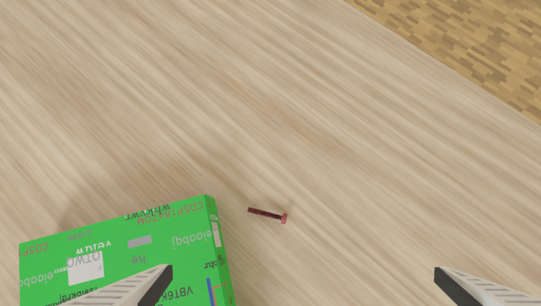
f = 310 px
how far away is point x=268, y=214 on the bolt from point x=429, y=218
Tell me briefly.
I get 109 mm.

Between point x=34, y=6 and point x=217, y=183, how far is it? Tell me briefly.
249 mm or so.

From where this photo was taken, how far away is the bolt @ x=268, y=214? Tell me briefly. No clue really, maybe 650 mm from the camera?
The bolt @ x=268, y=214 sits about 215 mm away.

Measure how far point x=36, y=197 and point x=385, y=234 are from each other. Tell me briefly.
Estimated: 261 mm.

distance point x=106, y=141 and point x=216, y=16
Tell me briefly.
140 mm or so.

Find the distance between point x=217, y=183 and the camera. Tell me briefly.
Close to 230 mm.

